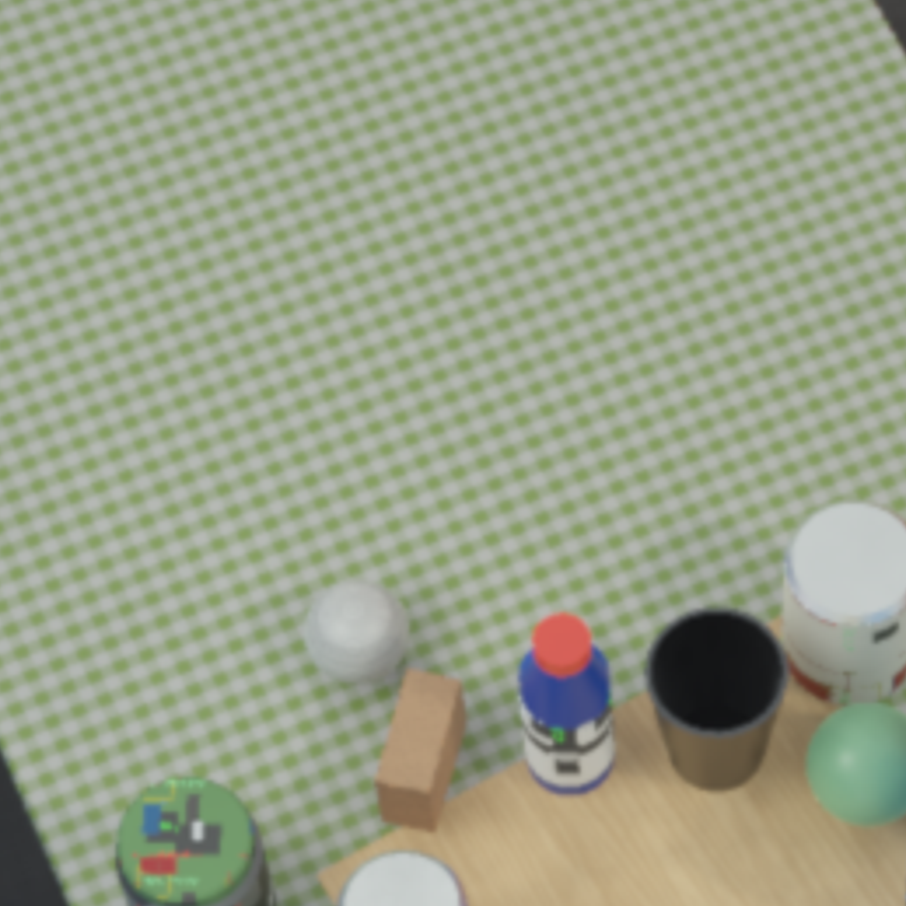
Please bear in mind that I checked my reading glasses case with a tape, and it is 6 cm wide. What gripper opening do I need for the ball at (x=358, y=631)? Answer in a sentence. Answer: It's about 5 cm across.
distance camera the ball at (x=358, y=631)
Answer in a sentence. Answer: The ball at (x=358, y=631) sits about 232 cm away.
